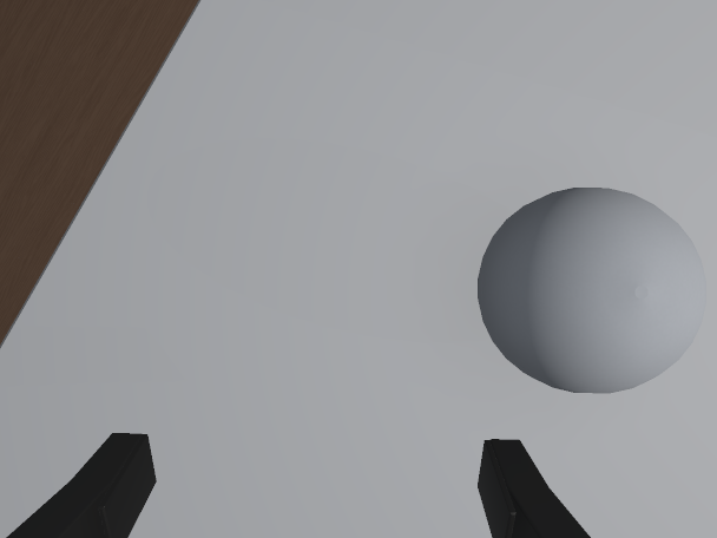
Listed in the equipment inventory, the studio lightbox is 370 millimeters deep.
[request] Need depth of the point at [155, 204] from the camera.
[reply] about 190 millimeters
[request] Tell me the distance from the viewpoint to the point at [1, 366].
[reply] about 188 millimeters
